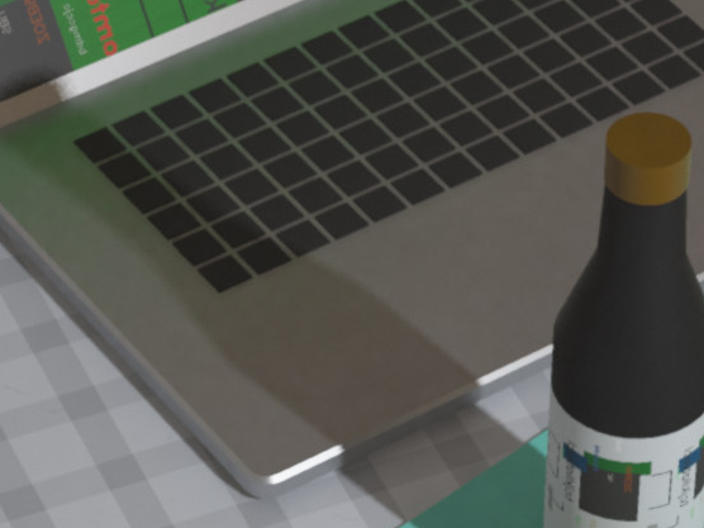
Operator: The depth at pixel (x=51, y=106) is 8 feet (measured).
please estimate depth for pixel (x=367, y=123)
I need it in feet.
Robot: Around 8 feet
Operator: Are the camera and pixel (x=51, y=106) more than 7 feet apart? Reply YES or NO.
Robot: YES
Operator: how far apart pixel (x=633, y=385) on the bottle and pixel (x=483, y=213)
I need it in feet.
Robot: Around 1 foot
